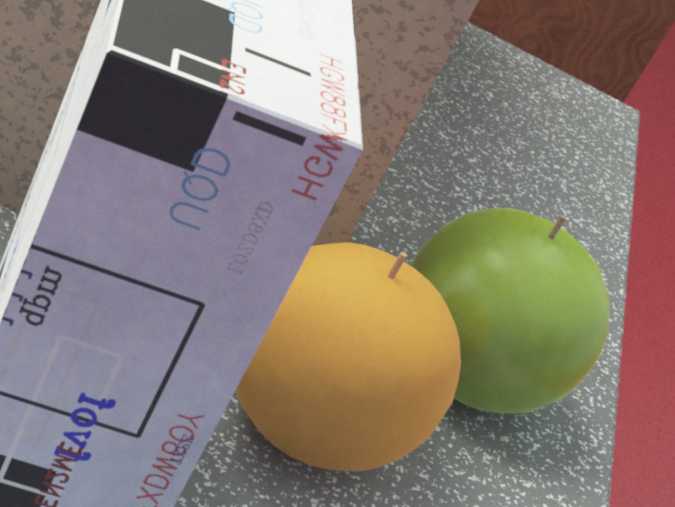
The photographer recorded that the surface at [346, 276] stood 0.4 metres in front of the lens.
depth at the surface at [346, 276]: 0.4 metres
